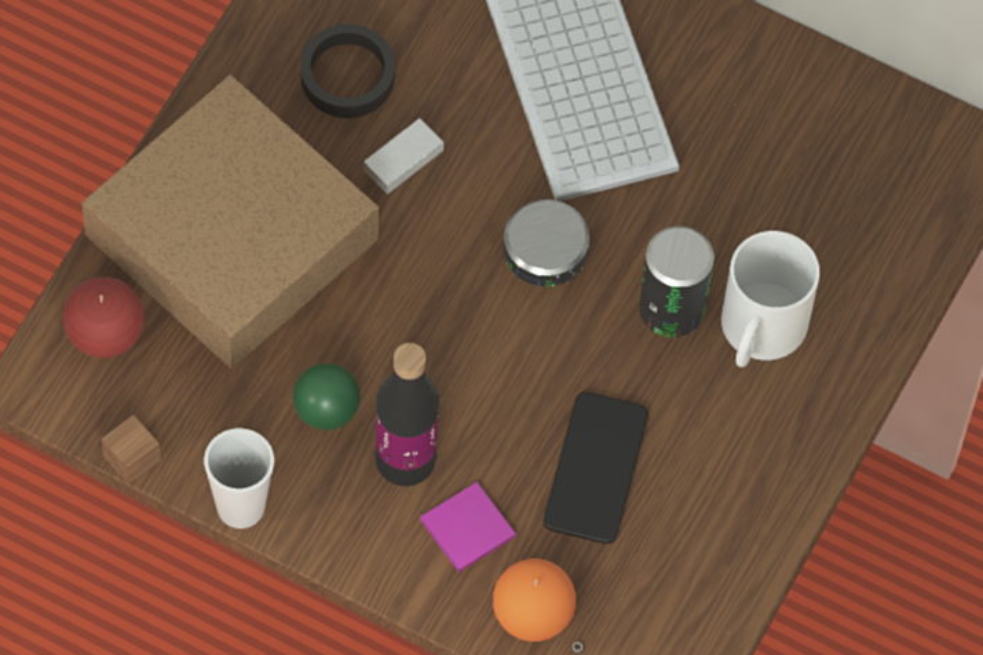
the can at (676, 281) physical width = 6 cm
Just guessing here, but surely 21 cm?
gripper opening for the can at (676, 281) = 6 cm
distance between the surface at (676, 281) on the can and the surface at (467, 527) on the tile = 32 cm
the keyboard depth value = 471 cm
